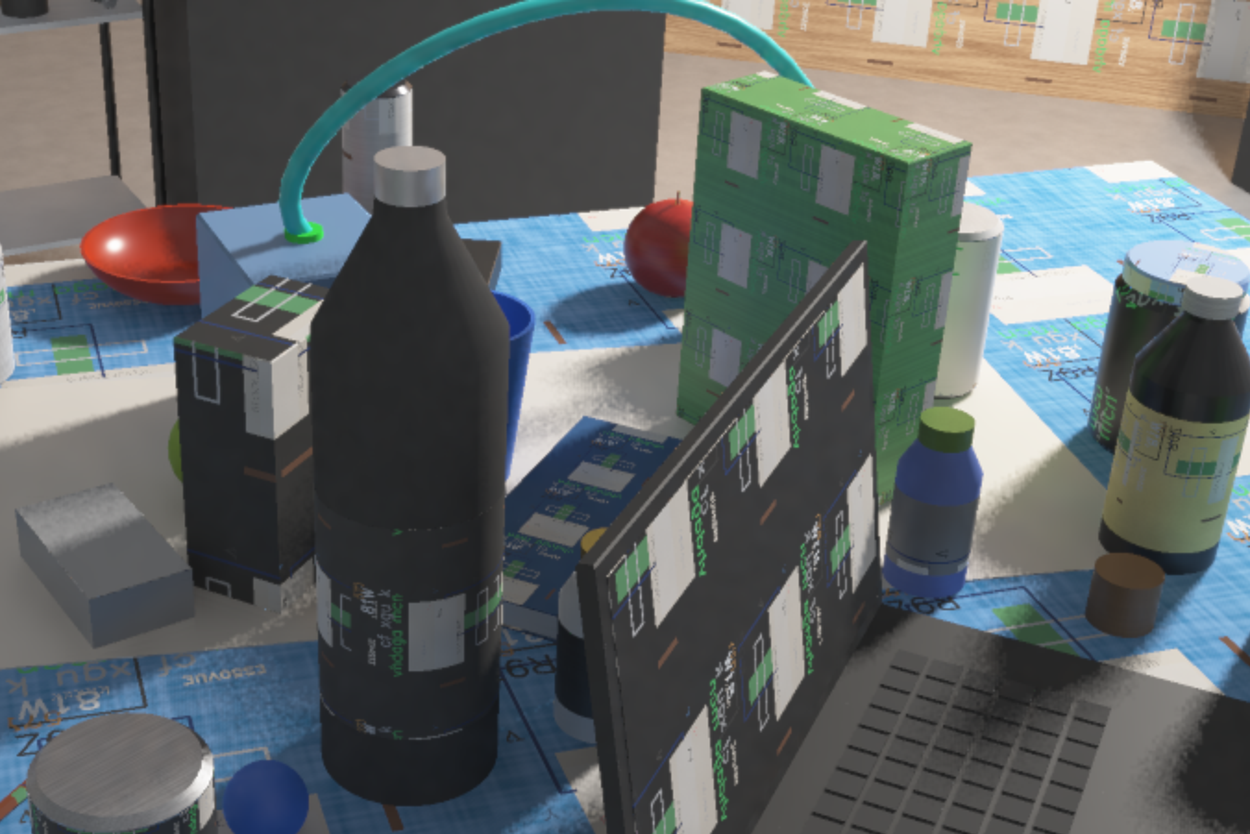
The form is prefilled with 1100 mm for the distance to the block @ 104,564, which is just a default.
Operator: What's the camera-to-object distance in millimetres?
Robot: About 1026 mm
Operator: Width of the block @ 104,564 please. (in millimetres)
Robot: About 66 mm
